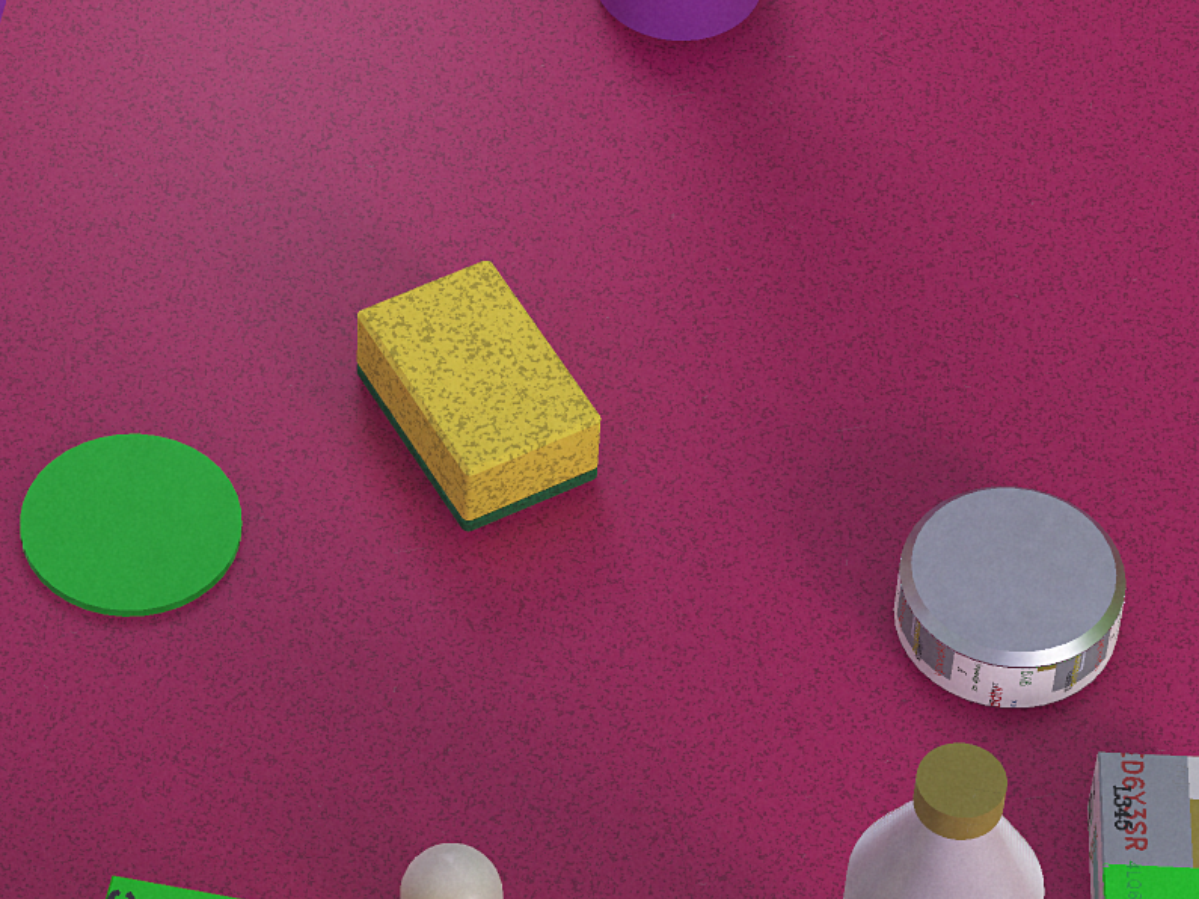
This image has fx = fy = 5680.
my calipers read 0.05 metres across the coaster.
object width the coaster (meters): 0.05
